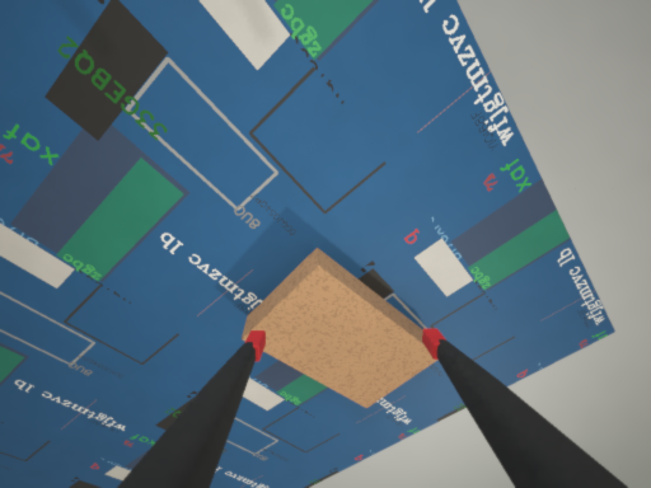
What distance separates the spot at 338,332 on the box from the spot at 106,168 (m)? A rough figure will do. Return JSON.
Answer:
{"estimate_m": 0.22}
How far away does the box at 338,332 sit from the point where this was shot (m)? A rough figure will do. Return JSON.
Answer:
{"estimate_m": 0.26}
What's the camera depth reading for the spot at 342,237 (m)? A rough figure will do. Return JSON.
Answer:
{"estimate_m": 0.25}
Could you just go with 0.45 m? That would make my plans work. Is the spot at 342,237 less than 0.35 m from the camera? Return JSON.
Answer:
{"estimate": true}
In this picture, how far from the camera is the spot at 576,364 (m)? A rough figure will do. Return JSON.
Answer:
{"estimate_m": 1.61}
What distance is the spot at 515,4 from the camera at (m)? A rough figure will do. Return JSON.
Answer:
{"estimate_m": 0.83}
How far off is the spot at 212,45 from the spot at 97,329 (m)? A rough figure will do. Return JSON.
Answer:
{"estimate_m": 0.27}
